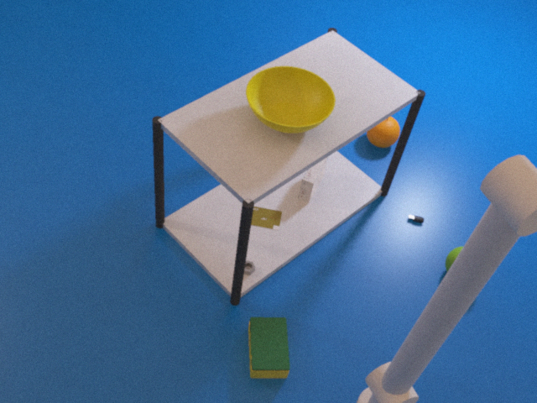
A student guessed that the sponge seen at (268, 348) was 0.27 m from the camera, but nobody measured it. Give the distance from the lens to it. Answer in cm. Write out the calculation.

Actual size ≈ 11.5 cm
Edges: (268, 317), (270, 378)
Size in pixels = √((270 - 268)² + (378 - 317)²) = 61 px
Focal length ≈ 670 px
Distance from the camera = focal length × actual size / size in pixels = 670 × 11.5 / 61 = 126.3 cm
